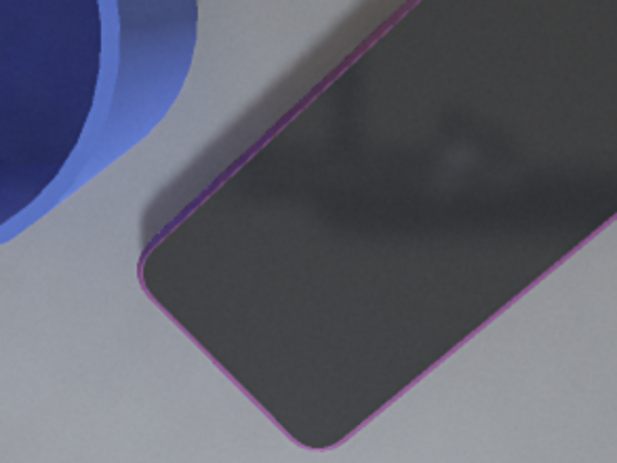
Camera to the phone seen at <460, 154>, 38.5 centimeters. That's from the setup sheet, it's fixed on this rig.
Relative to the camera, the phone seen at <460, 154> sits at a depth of 38.5 centimeters.
